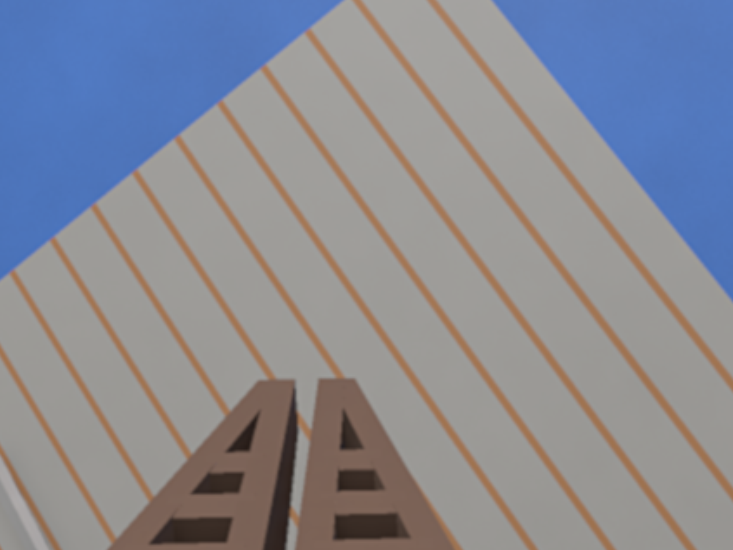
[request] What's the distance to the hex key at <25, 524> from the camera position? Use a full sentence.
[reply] Measured from the camera, the hex key at <25, 524> is 25.2 centimetres away.
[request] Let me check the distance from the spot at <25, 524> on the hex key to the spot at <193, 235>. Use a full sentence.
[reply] A string stretched from the spot at <25, 524> on the hex key to the spot at <193, 235> would measure 9.2 centimetres.
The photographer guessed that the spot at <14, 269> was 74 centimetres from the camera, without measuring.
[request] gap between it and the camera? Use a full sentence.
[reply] The camera is separated from the spot at <14, 269> by 26.5 centimetres.
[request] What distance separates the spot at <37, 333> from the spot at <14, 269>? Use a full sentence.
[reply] The segment joining the spot at <37, 333> and the spot at <14, 269> has a length of 2 centimetres.
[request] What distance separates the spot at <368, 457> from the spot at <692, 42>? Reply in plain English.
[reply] Straight-line distance, the spot at <368, 457> to the spot at <692, 42>: 16.7 centimetres.
